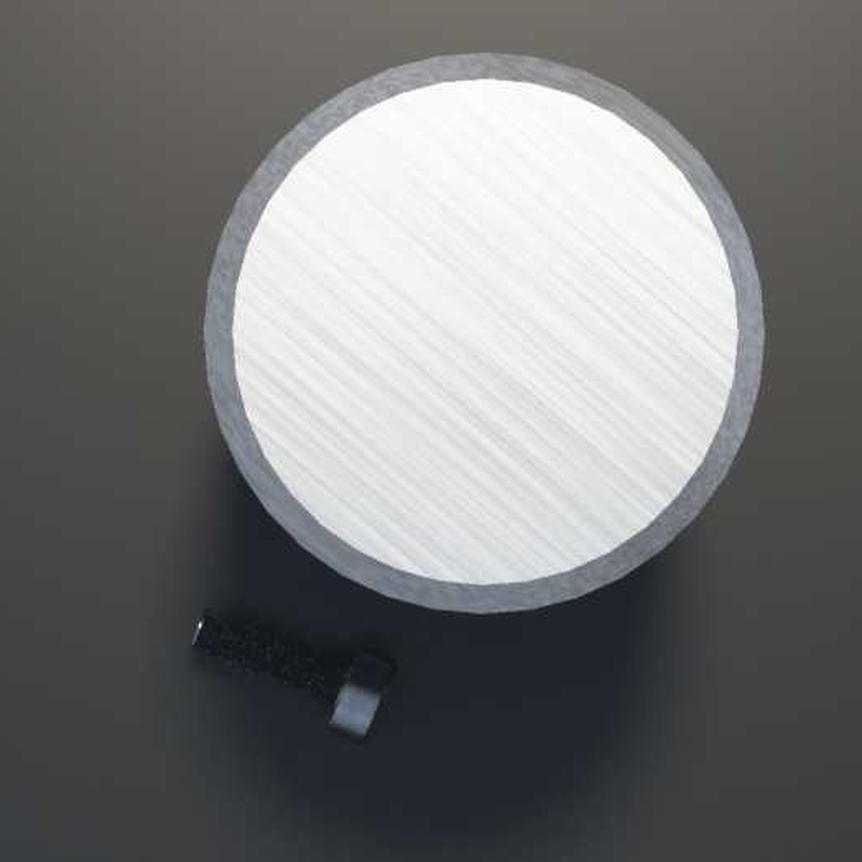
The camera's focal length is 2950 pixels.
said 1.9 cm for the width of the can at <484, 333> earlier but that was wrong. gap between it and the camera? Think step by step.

Physical size: about 7.3 cm
Opposite edges: (287, 530), (682, 135)
Size in the image = sqrt((682 - 287)^2 + (530 - 135)^2) = 559 px
Depth = focal length * physical size / size in the image = 2950 * 7.3 / 559 = 38.5 cm
